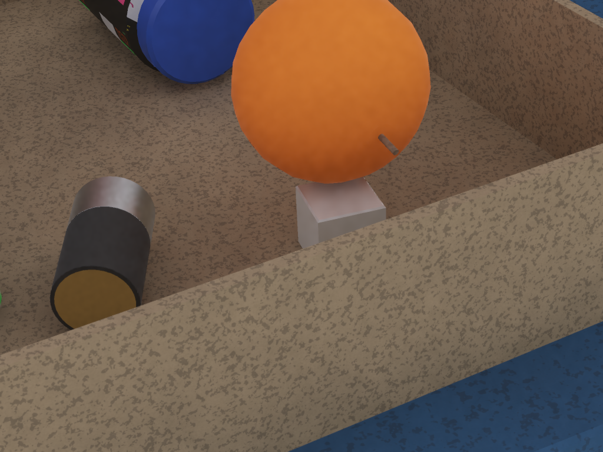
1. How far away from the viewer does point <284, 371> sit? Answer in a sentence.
Measured from the camera, point <284, 371> is 430 mm away.
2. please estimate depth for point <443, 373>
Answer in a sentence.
The range from the camera to point <443, 373> is 469 mm.
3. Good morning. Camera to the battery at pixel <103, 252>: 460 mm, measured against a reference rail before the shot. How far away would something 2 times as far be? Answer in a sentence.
That comes to 920 mm.
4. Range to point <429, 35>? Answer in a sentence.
Relative to the camera, point <429, 35> sits at a depth of 616 mm.
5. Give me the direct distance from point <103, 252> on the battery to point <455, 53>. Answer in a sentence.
From point <103, 252> on the battery to point <455, 53> it is 214 mm.
